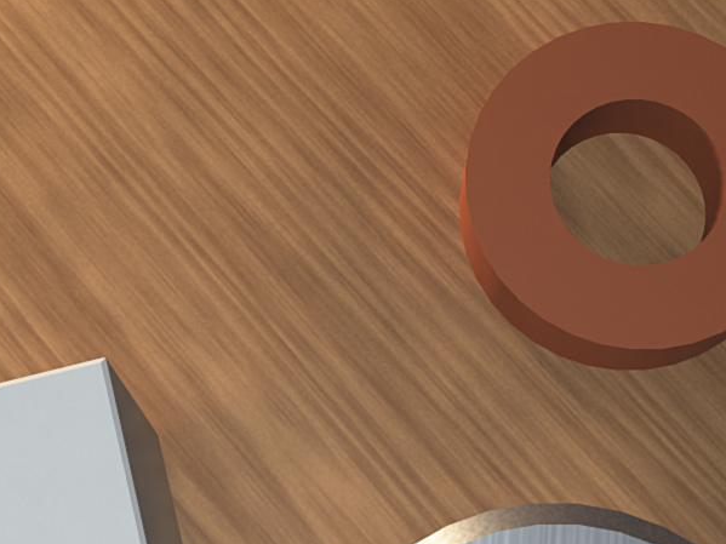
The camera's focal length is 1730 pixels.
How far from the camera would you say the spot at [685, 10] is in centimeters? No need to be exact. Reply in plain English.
Close to 35 centimetres.
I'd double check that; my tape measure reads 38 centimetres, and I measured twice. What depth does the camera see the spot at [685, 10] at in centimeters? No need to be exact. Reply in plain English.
The answer is 38 centimetres.
